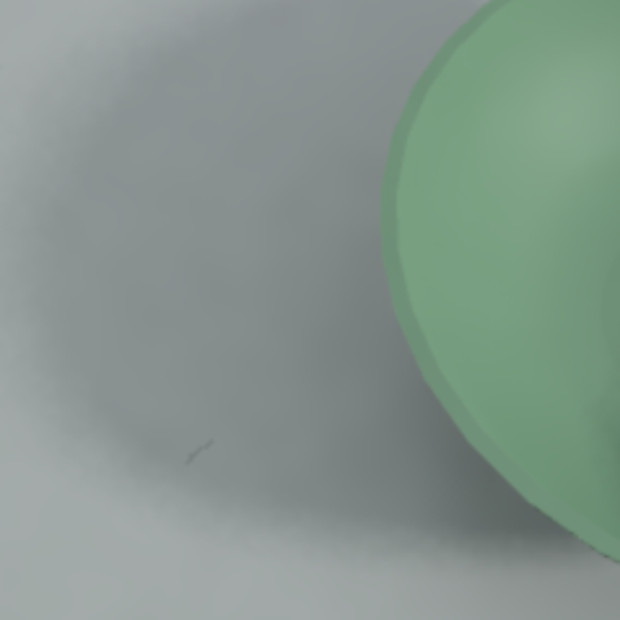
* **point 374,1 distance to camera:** 26.6 cm
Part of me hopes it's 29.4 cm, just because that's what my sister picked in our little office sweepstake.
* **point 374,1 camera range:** 26.6 cm
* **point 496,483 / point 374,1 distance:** 13.7 cm
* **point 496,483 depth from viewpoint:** 19.4 cm
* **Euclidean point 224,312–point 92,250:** 3.5 cm
